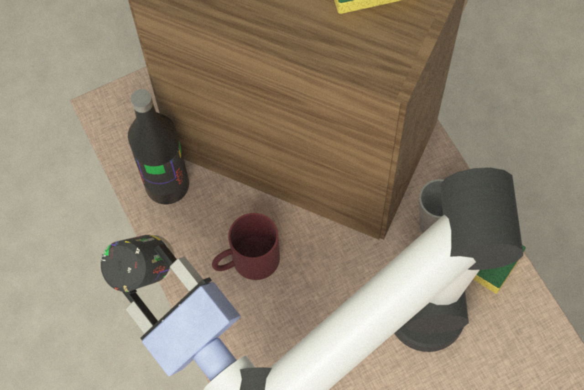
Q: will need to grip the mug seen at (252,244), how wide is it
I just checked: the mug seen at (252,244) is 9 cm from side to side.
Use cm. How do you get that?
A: True span: about 9.0 cm (given)
There's nothing to calculate: the width is 9.0 cm.
